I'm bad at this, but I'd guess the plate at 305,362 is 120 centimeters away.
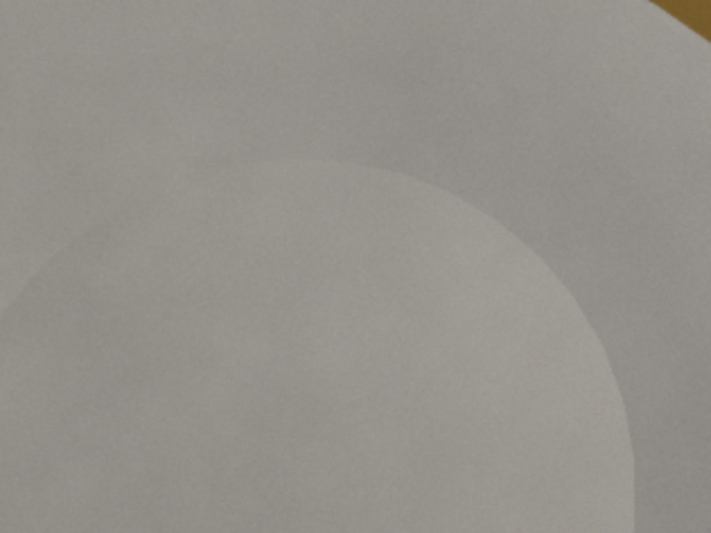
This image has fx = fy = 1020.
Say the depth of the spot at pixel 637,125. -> That's 20.6 centimeters.
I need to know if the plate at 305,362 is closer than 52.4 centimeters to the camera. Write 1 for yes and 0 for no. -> 1
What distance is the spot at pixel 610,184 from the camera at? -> Looks like 20.7 centimeters.
